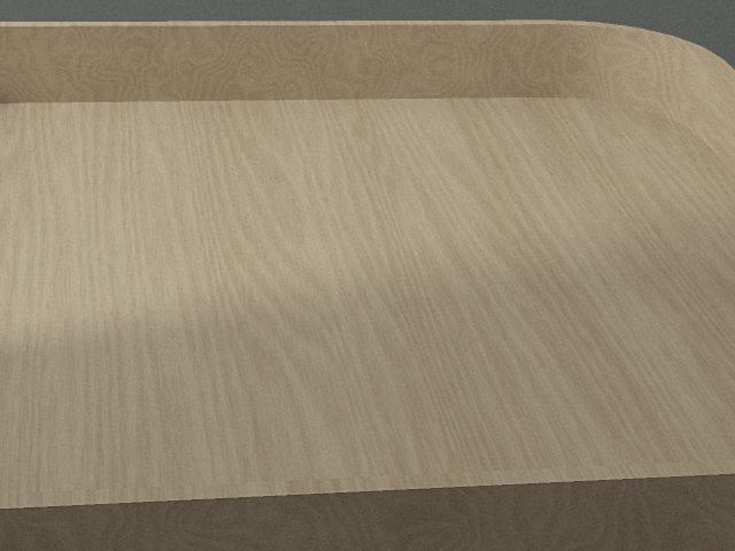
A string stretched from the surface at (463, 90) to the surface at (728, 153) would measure 9.8 cm.
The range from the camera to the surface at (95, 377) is 39.5 cm.
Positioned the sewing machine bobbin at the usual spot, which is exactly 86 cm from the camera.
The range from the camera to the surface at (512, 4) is 70.9 cm.
